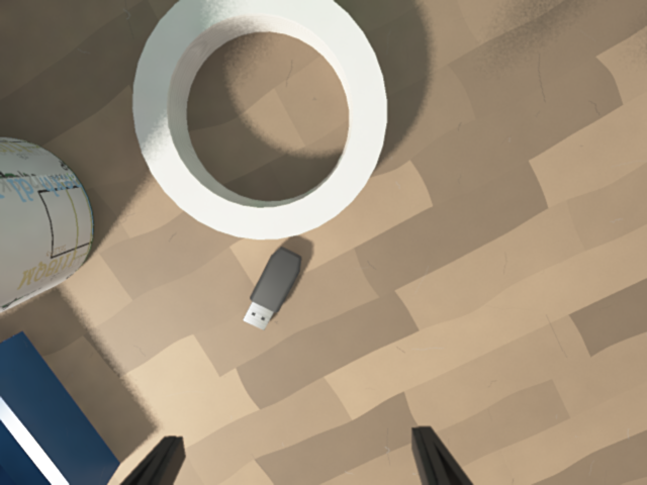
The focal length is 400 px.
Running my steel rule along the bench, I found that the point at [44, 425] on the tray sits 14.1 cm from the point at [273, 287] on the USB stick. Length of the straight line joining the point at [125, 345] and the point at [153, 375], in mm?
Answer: Roughly 23 millimetres.
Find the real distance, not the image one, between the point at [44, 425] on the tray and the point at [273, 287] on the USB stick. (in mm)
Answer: 141 millimetres.
